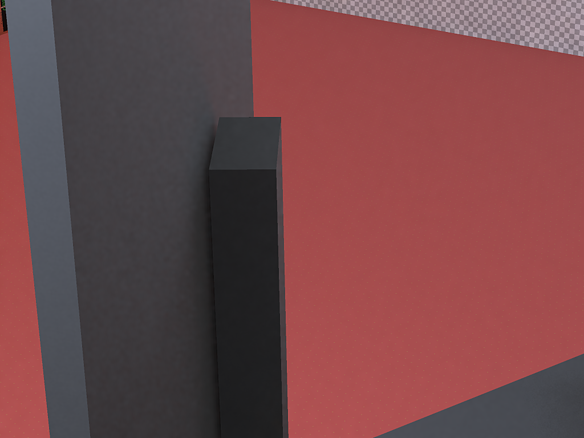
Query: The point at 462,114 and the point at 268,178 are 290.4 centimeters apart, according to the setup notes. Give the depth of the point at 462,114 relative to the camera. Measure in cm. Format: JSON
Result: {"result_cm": 341}
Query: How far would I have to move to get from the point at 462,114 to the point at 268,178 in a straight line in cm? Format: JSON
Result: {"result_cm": 290.4}
